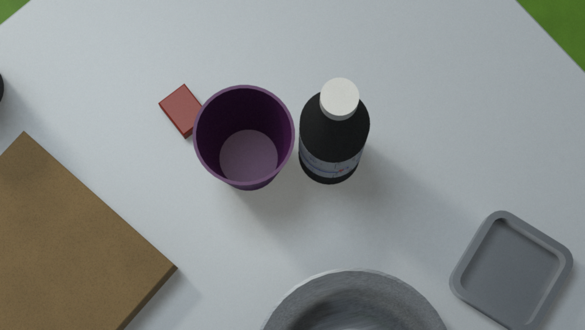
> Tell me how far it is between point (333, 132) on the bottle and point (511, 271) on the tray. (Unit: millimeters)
Approximately 265 millimetres
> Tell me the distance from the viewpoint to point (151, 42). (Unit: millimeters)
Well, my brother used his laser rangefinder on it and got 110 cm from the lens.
1100 millimetres
